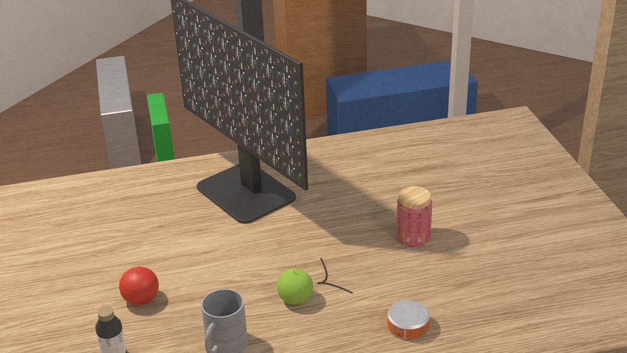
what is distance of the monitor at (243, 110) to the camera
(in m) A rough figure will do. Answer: about 2.1 m
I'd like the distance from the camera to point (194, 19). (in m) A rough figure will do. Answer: about 2.1 m
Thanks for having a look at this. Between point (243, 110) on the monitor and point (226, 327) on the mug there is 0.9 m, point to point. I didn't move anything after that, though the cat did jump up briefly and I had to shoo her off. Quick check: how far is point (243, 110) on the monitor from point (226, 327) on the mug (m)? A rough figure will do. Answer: 0.9 m
